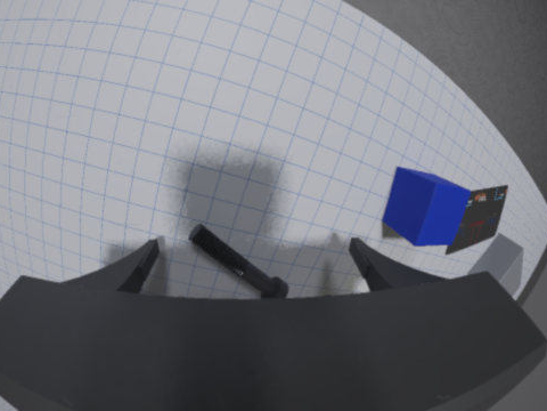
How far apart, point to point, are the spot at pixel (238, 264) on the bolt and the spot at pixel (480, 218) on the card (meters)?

The segment joining the spot at pixel (238, 264) on the bolt and the spot at pixel (480, 218) on the card has a length of 0.2 metres.

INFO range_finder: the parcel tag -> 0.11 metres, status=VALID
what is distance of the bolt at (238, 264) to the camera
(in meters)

The camera is separated from the bolt at (238, 264) by 0.12 metres.

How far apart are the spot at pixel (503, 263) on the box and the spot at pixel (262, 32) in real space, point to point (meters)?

Going straight from the spot at pixel (503, 263) on the box to the spot at pixel (262, 32) covers 0.27 metres.

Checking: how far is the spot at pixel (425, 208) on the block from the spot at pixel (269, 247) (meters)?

The straight-line distance between the spot at pixel (425, 208) on the block and the spot at pixel (269, 247) is 0.08 metres.

